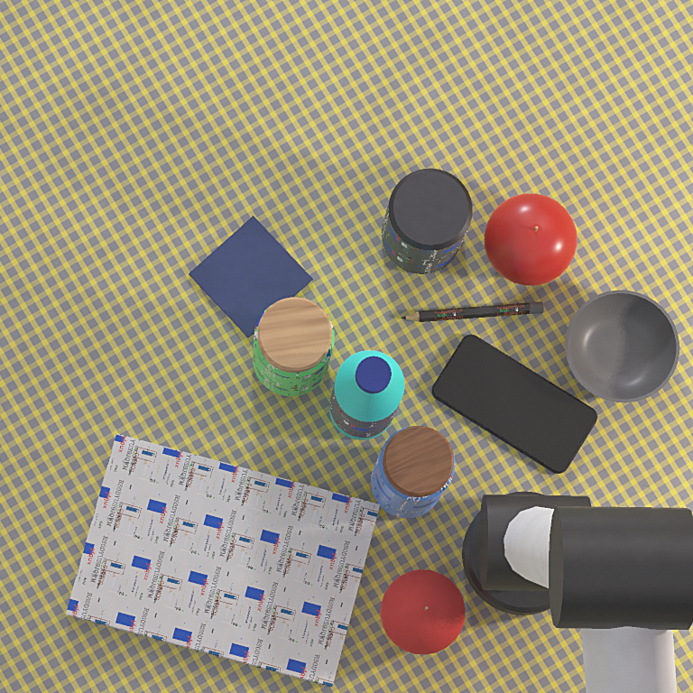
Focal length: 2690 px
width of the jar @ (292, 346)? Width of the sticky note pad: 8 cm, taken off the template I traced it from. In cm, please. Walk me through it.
Distance ≈ 231.7 cm
Endpoints: (254, 342), (331, 351)
Size in the image = √((331 - 254)² + (351 - 342)²) = 78 px
Physical size = distance × size in the image / focal length = 231.7 × 78 / 2690 = 6.7 cm
